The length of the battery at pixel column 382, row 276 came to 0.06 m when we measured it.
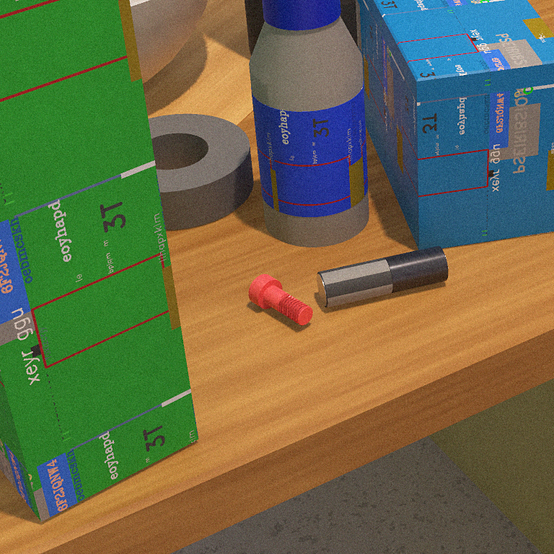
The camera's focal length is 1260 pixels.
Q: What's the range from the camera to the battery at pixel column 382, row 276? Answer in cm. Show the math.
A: True size = 6.0 cm (as stated)
Endpoints: (318, 290), (446, 262)
Size in pixels = √((446 - 318)² + (290 - 262)²) = 131 px
Depth = focal length × true size / size in pixels = 1260 × 6.0 / 131 = 57.7 cm
